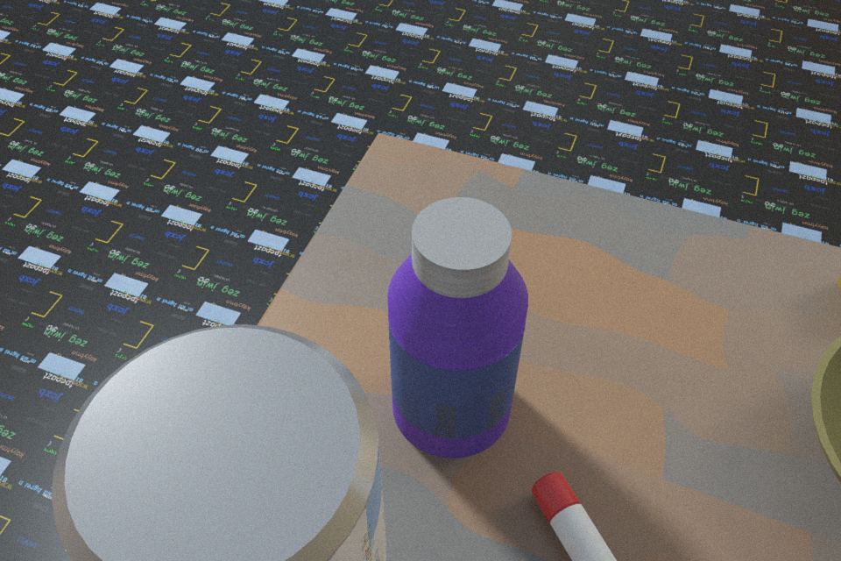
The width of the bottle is 4.3 cm.
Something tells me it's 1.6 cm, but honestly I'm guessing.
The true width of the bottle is 4.3 cm.
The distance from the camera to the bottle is 24.9 cm.
